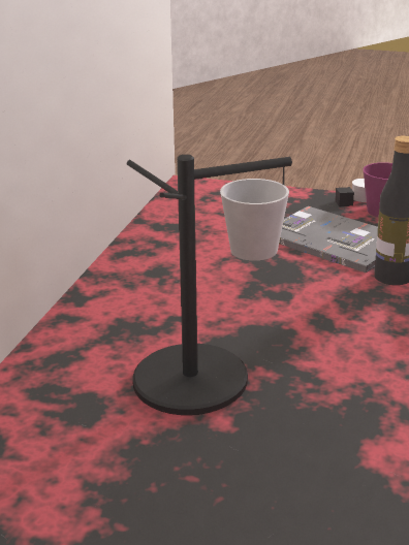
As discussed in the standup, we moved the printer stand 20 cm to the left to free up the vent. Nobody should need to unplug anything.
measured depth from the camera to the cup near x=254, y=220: 98 cm
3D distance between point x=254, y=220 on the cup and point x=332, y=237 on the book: 50 cm
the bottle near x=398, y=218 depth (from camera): 126 cm
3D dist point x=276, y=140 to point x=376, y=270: 275 cm
